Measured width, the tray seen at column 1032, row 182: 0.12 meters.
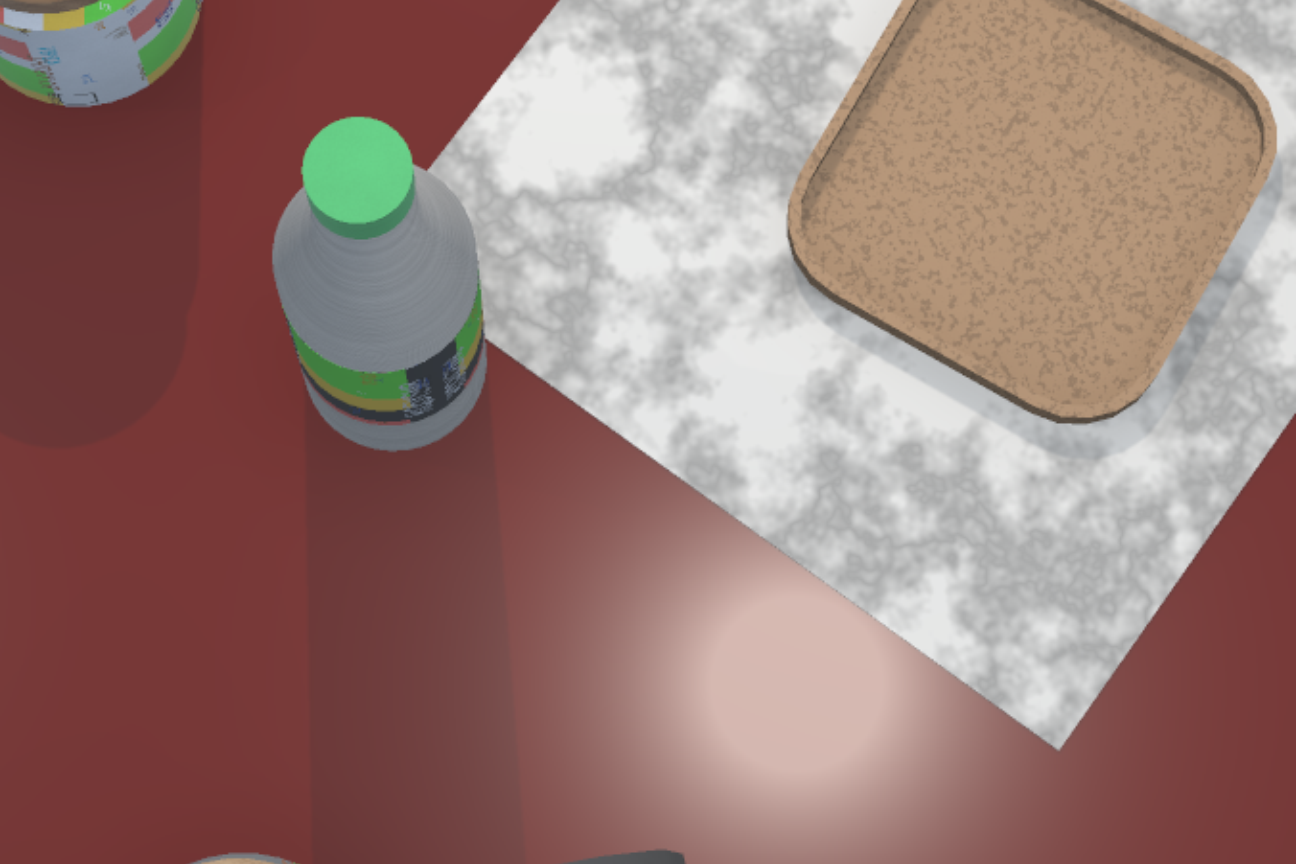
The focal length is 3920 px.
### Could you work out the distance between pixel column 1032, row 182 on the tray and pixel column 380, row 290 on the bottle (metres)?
0.249

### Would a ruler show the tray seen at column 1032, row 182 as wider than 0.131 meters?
Nope

